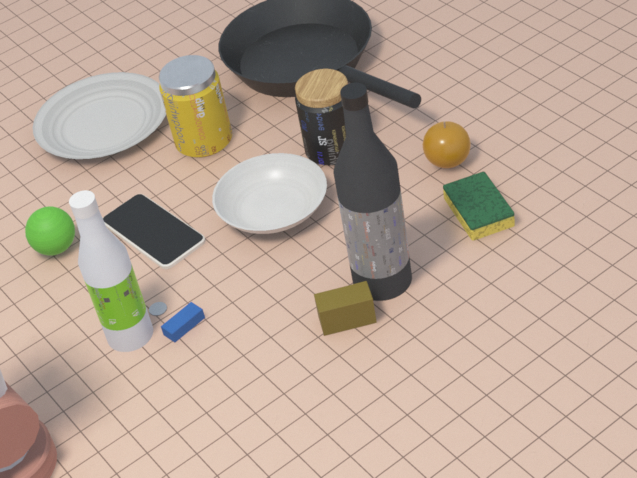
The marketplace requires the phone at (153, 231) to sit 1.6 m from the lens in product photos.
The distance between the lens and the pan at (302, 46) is 2.04 m.
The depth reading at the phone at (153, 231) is 1.76 m.
